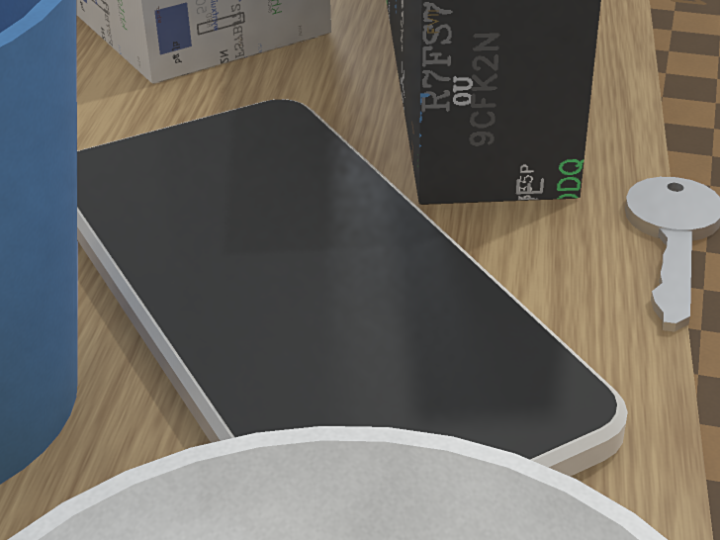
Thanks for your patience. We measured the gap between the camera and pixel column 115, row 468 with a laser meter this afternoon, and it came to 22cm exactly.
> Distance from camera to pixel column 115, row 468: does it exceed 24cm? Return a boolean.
false
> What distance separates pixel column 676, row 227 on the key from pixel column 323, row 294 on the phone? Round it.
approx. 8cm
